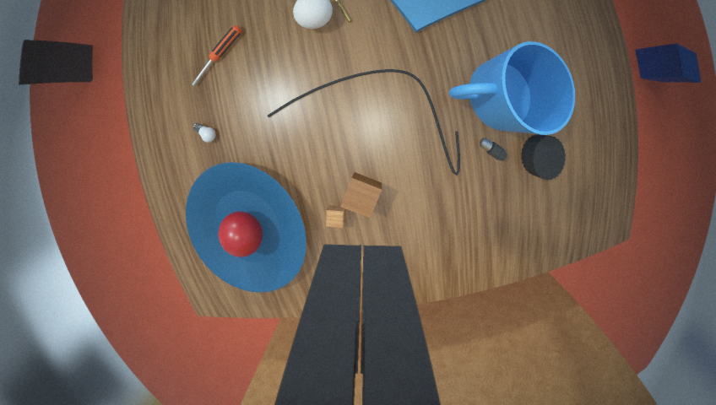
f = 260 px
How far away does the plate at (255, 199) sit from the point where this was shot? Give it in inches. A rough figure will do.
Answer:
12 inches
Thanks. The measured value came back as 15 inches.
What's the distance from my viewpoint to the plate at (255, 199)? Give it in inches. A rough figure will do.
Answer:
15 inches
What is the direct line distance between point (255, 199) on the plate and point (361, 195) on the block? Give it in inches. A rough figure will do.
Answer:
7 inches
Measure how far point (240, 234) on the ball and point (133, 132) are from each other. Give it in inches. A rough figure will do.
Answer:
14 inches
